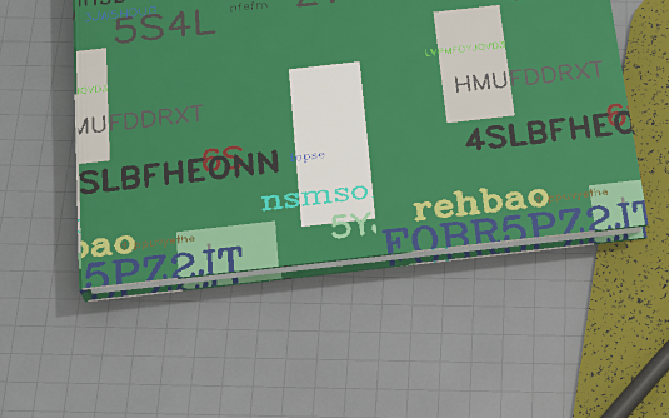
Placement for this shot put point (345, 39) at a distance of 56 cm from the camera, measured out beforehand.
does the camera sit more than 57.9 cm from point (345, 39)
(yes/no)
No.

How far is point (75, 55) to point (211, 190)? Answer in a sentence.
I get 6.3 cm.

